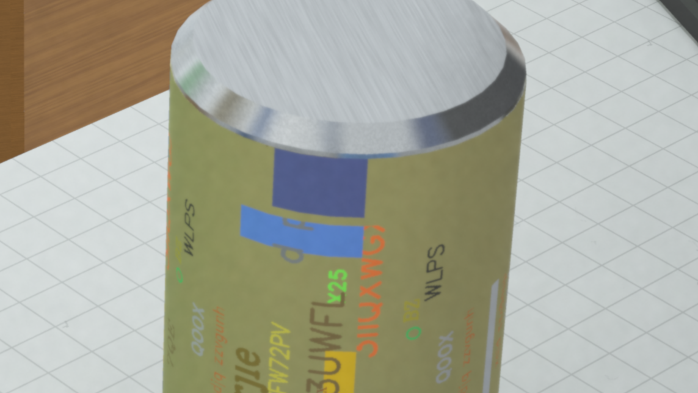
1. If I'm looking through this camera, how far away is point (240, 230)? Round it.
Roughly 24in
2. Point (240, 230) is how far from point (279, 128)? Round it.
Roughly 1in
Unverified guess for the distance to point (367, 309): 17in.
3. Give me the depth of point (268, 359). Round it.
Roughly 25in
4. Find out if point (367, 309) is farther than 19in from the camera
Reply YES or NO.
YES
